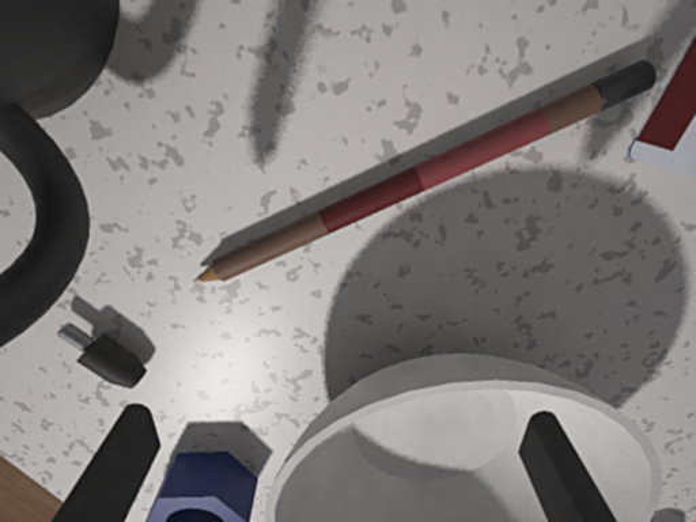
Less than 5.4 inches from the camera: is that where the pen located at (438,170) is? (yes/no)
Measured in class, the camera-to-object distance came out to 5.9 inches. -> no
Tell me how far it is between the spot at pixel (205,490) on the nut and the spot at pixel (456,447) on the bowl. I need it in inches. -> roughly 5.7 inches
